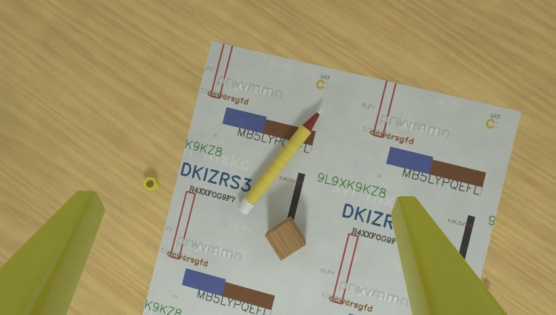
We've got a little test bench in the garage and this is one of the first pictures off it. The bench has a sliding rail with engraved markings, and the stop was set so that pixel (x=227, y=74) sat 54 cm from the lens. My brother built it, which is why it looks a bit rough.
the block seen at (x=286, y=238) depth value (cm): 49
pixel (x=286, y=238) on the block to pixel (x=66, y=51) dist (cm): 41.3
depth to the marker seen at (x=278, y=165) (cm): 51.4
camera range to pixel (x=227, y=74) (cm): 54
